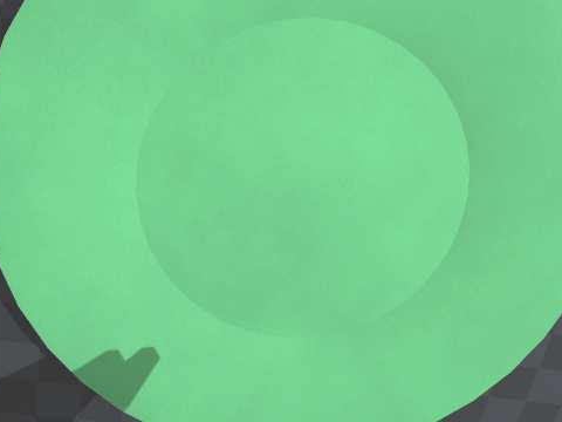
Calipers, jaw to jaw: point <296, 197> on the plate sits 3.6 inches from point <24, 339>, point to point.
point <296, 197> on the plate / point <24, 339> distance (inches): 3.6
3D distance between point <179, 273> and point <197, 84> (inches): 2.1
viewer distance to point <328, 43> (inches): 5.5
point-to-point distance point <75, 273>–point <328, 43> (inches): 3.5
